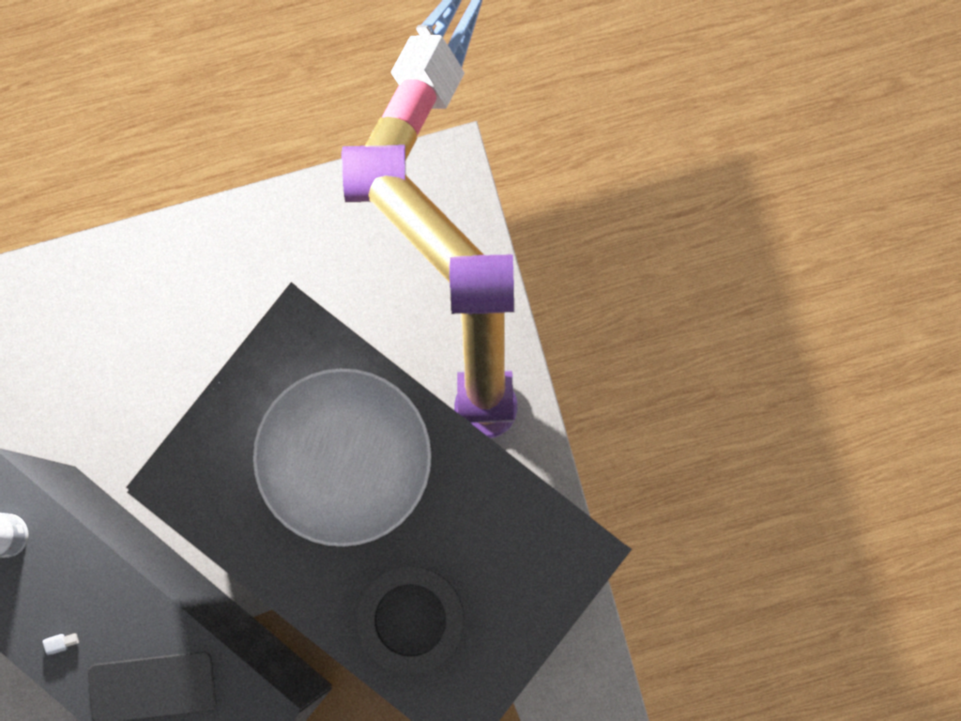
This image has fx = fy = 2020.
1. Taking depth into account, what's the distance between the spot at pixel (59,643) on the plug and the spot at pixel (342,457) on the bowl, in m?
0.46
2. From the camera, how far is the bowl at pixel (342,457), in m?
2.18
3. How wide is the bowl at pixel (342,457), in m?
0.19
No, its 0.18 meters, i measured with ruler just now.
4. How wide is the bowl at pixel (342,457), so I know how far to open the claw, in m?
0.18
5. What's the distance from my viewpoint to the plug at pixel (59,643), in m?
2.28
